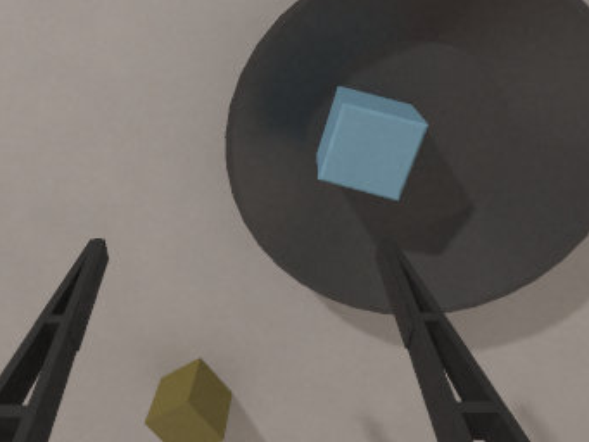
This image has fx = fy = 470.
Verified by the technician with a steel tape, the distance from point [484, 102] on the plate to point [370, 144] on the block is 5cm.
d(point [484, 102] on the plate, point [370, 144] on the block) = 5cm
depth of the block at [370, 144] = 15cm
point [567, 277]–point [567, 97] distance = 8cm
